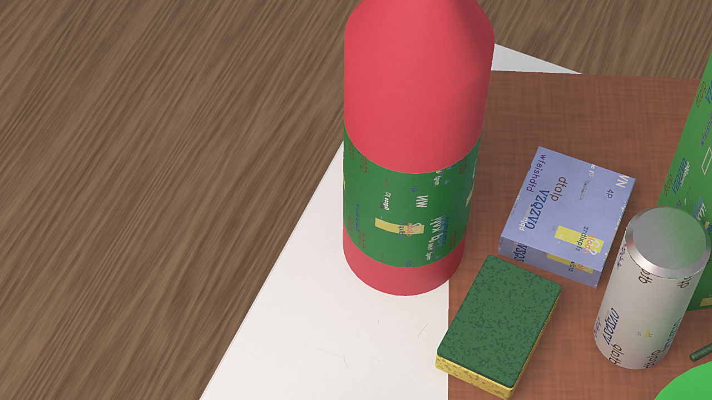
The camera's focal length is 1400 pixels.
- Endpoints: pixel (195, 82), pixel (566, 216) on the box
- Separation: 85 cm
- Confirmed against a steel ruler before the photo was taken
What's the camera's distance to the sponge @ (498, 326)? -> The distance from the camera to the sponge @ (498, 326) is 70.1 cm.
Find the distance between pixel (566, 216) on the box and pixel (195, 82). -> Measured point to point, pixel (566, 216) on the box and pixel (195, 82) are 85 cm apart.
